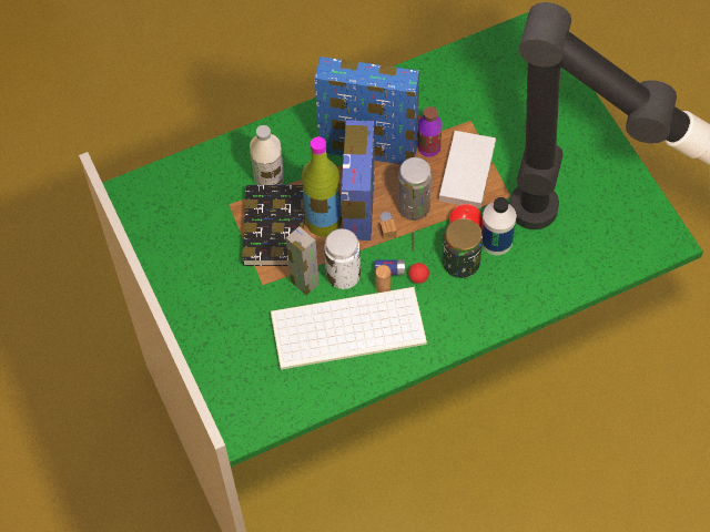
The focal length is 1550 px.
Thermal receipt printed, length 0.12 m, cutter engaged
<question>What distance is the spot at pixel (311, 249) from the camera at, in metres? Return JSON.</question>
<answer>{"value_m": 3.09}</answer>
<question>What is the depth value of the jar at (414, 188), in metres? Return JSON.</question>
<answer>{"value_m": 3.18}</answer>
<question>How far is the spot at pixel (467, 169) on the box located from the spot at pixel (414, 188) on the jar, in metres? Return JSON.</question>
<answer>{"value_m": 0.2}</answer>
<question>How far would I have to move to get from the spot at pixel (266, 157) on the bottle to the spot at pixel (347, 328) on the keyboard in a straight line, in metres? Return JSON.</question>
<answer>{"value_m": 0.4}</answer>
